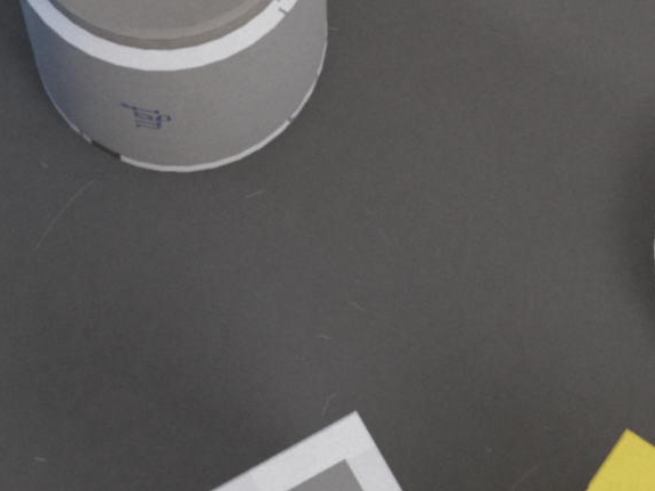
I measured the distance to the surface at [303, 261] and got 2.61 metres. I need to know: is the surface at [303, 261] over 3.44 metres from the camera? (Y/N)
N
